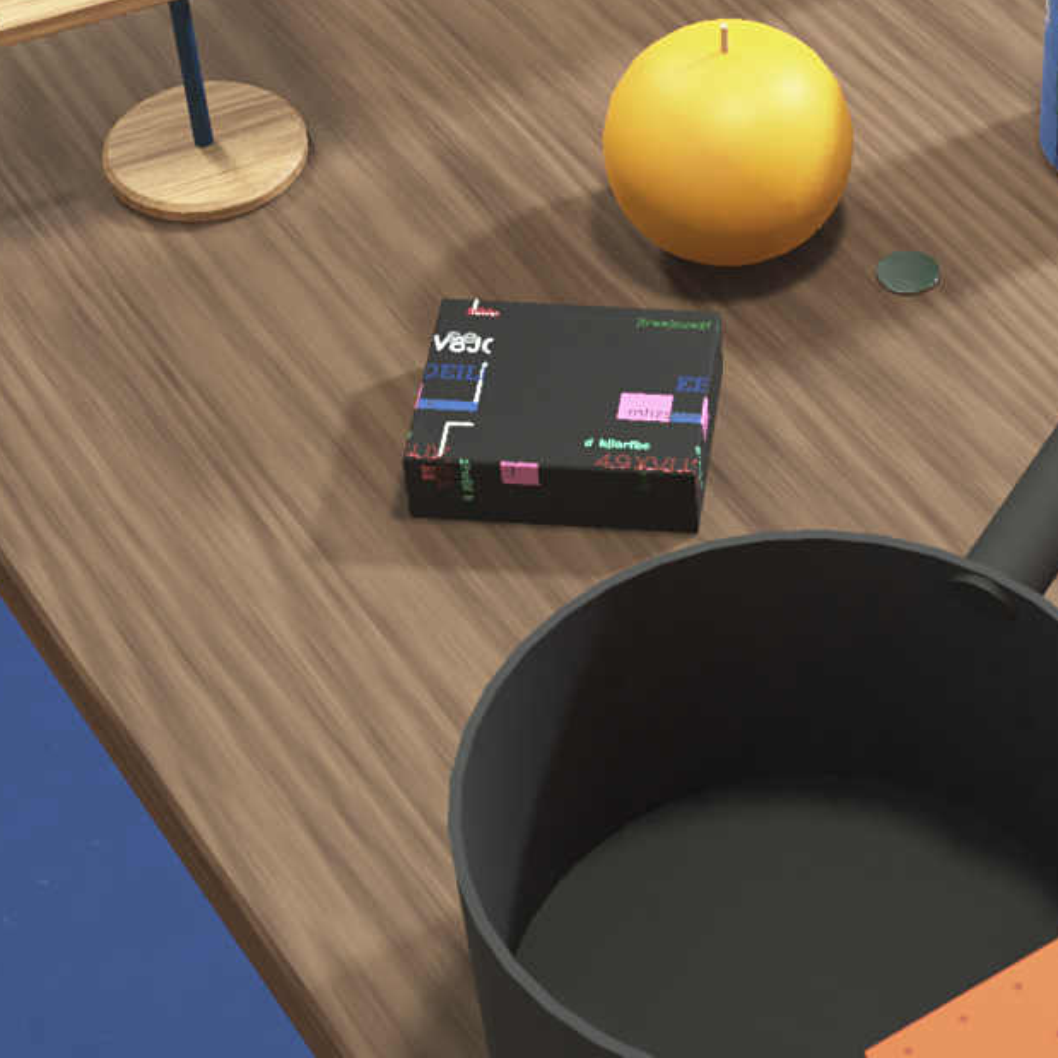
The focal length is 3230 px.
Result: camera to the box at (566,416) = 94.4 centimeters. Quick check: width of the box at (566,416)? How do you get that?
Distance from the camera = 94.4 cm (as stated)
Opposite edges: (415, 406), (712, 423)
Span in the image = √((712 - 415)² + (423 - 406)²) = 297 px
Physical span = distance from the camera × span in the image / focal length = 94.4 × 297 / 3230 = 8.7 cm
